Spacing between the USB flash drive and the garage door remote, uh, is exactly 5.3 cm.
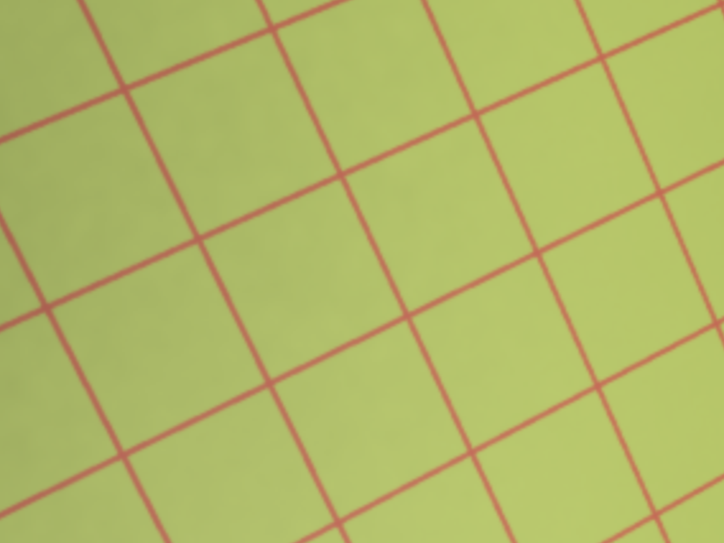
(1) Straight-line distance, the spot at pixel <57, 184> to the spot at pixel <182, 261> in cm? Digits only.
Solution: 1.1
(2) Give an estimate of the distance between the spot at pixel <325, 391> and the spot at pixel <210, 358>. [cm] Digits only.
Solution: 0.9
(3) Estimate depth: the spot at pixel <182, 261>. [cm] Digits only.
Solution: 11.4
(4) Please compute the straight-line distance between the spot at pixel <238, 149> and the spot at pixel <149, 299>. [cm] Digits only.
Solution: 1.4
